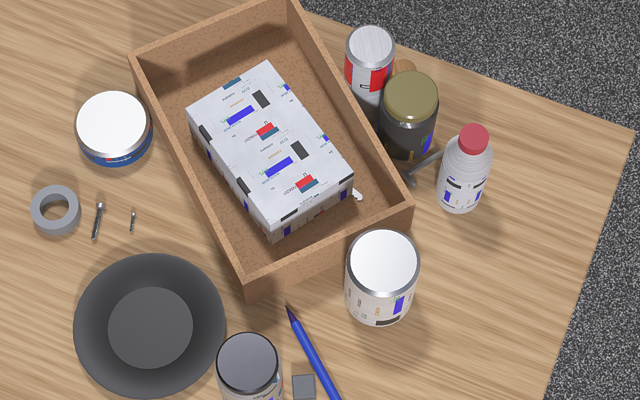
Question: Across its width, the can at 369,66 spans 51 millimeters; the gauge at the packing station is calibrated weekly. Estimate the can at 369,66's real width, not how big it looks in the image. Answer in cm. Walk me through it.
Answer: Real size = 5.1 cm (given)
No estimate is needed, so the answer is 5.1 cm.
